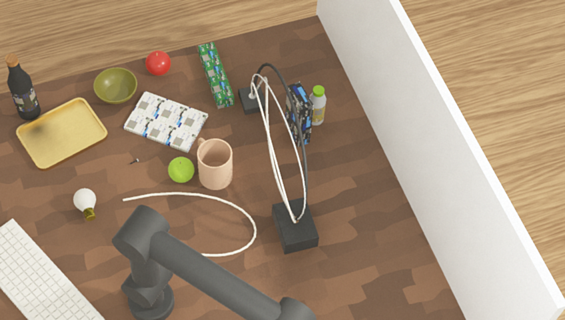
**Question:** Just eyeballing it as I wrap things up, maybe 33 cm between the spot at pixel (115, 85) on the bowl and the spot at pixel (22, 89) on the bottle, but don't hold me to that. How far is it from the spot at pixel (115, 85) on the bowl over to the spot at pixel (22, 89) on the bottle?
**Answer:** Roughly 28 cm.

